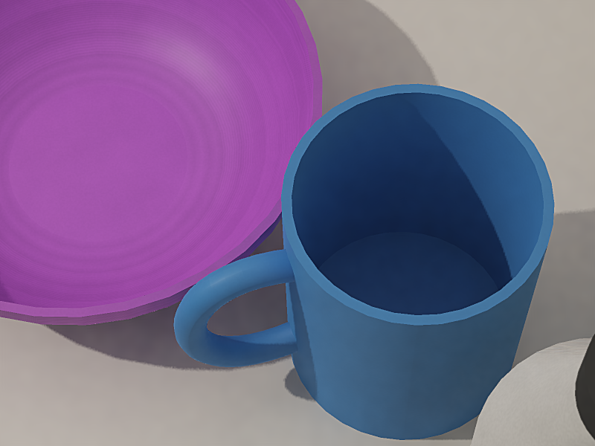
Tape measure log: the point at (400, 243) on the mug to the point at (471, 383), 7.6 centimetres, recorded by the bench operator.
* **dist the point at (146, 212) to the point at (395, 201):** 8.9 centimetres
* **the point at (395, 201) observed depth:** 51.1 centimetres
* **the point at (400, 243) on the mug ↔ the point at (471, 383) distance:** 7.6 centimetres
